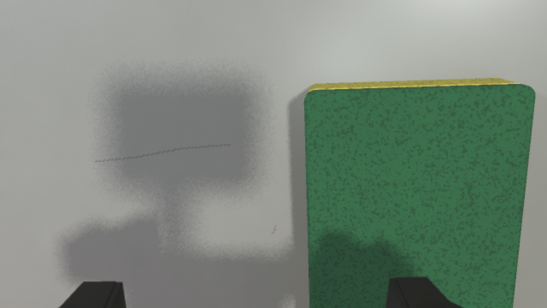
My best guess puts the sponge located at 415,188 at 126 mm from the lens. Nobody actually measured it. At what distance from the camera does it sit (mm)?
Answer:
Looks like 150 millimeters.
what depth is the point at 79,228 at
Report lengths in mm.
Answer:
The camera is 202 millimeters from the point at 79,228.
